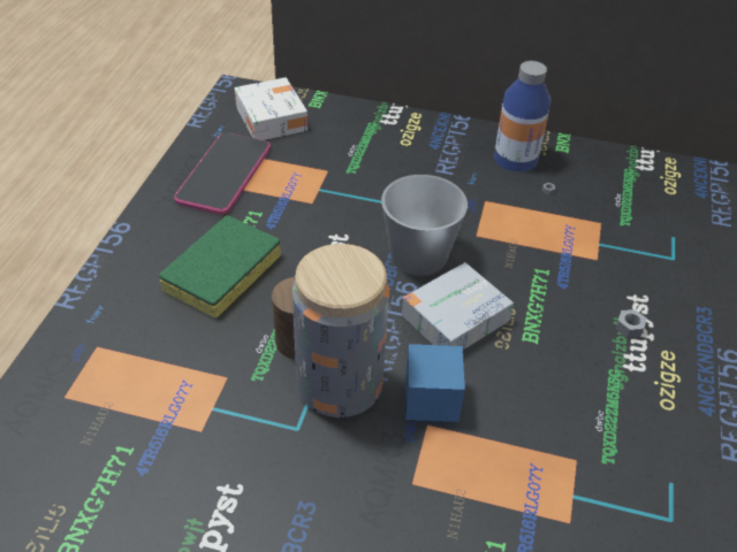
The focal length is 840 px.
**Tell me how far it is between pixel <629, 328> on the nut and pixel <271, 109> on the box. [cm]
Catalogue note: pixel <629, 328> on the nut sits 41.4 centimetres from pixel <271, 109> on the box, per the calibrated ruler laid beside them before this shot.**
41.4 centimetres

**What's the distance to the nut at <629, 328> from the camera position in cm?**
approximately 67.5 centimetres

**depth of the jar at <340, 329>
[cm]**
approximately 54.4 centimetres

